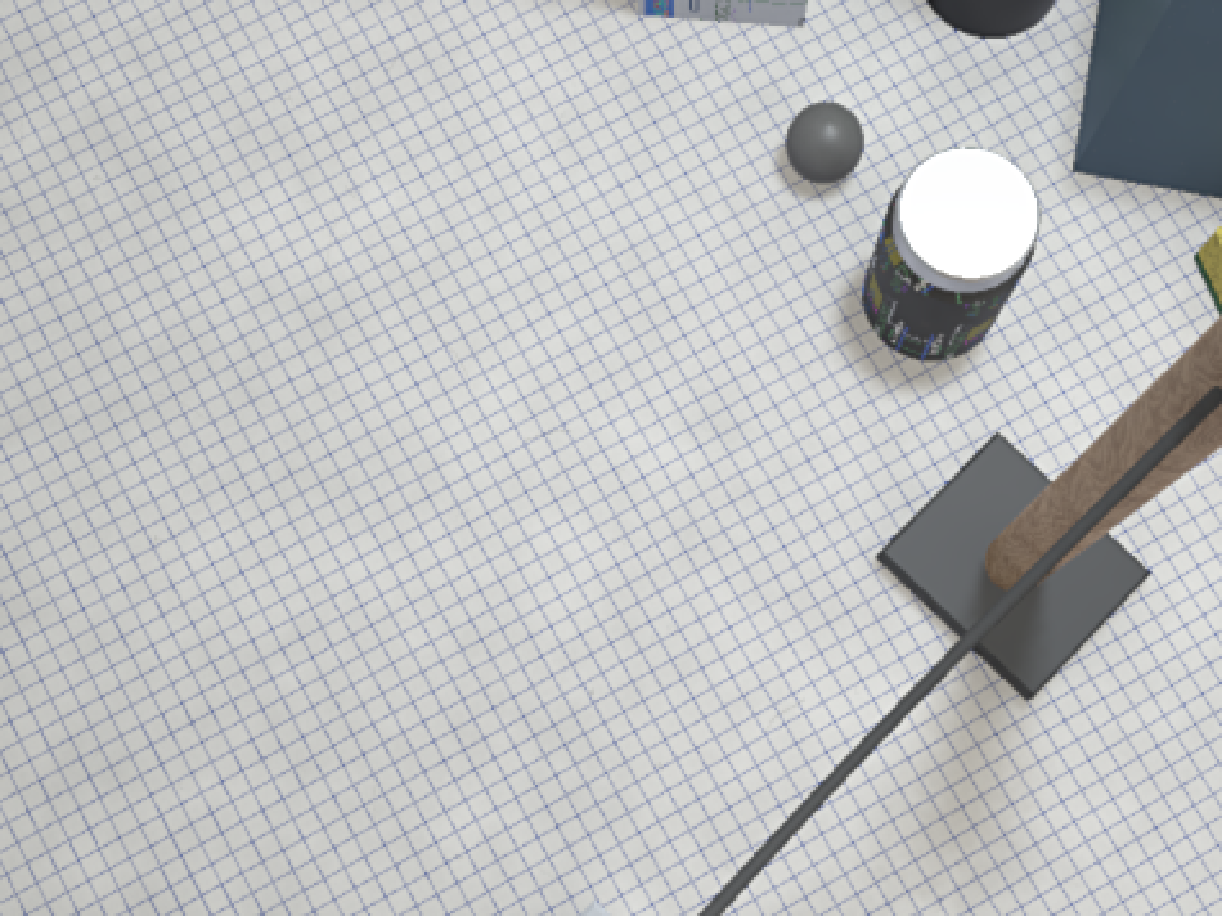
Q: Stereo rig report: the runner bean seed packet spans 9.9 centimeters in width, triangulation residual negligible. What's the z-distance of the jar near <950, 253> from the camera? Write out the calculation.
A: Real size ~ 6.6 cm
Endpoints: (883, 220), (1014, 286)
Size in the image = sqrt((1014 - 883)**2 + (286 - 220)**2) = 147 px
Focal length ~ 1460 px
Distance from the camera = focal length * real size / size in the image = 1460 * 6.6 / 147 = 65.6 cm
